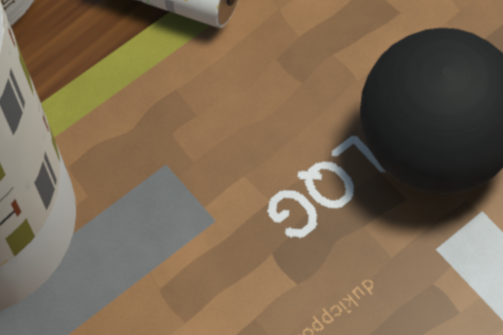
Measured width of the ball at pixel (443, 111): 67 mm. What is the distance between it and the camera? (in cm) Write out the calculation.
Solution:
Physical size ≈ 6.7 cm (as stated)
Endpoints: (384, 52), (501, 169)
Apparent size = √((501 - 384)² + (169 - 52)²) = 165 px
Focal length ≈ 1590 px
Depth = focal length × physical size / apparent size = 1590 × 6.7 / 165 = 64.6 cm
